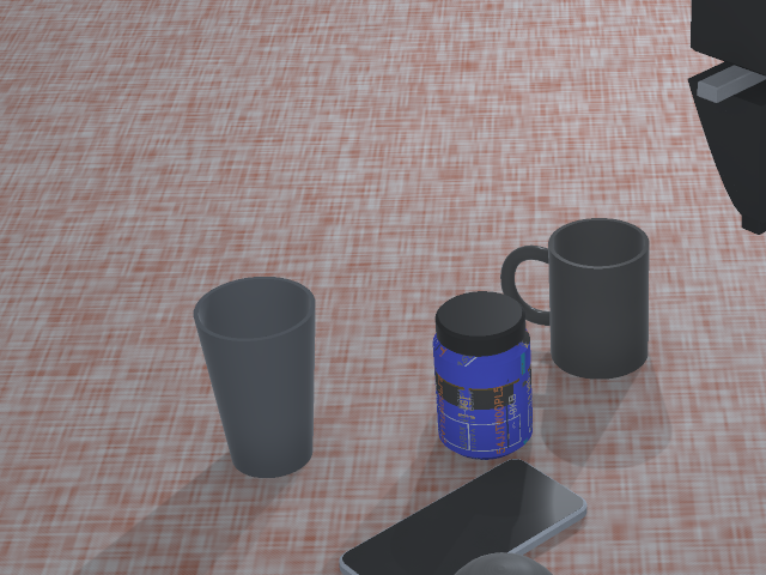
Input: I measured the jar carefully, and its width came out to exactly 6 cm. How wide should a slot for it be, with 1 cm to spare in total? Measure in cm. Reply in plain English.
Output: That comes to 7 cm.
